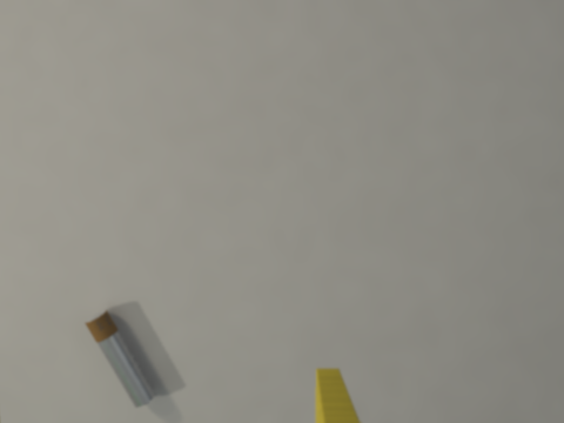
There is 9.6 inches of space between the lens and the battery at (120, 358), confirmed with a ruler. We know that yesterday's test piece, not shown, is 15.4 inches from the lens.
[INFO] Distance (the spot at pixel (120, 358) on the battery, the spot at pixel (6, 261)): 2.3 inches
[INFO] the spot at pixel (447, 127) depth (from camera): 9.1 inches
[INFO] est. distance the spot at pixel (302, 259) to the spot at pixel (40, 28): 5.1 inches
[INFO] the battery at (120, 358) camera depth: 9.6 inches
